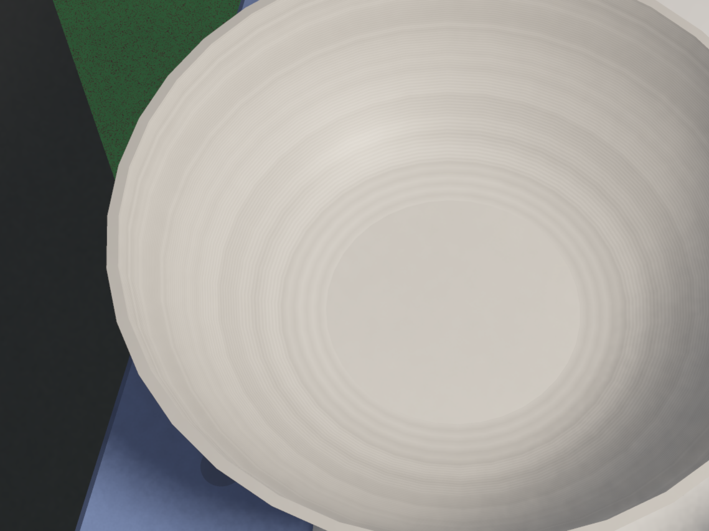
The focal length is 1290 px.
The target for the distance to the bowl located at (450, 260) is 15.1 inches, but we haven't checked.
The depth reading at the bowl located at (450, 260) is 15.6 inches.
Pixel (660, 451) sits 13.3 inches from the camera.
